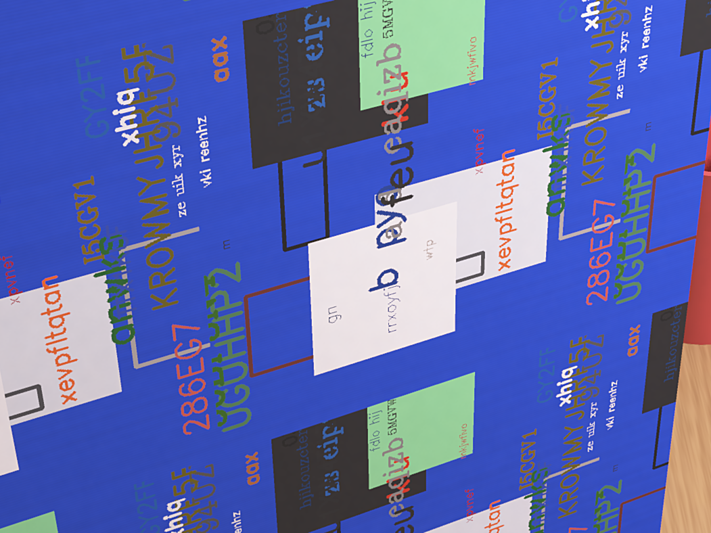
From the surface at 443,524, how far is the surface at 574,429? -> Approximately 4.2cm.
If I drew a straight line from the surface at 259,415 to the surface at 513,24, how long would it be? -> It's about 10.4cm.
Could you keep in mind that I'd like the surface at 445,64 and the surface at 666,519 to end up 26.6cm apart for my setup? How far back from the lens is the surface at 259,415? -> About 35.3cm.
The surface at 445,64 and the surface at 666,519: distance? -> Looks like 29.1cm.
